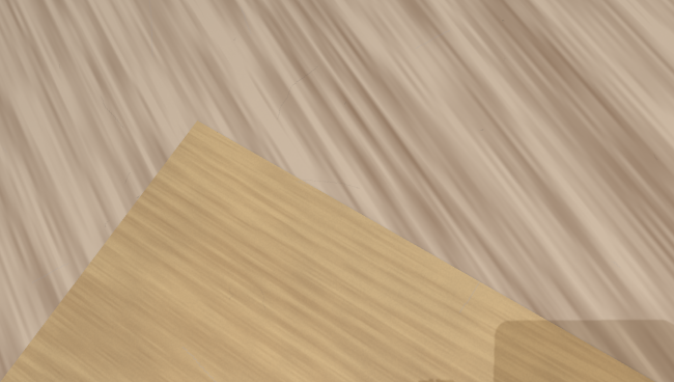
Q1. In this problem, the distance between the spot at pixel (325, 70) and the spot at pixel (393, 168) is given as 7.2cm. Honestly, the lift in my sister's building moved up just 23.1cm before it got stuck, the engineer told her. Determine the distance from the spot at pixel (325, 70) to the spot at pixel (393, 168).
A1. Going straight from the spot at pixel (325, 70) to the spot at pixel (393, 168) covers 7.2cm.

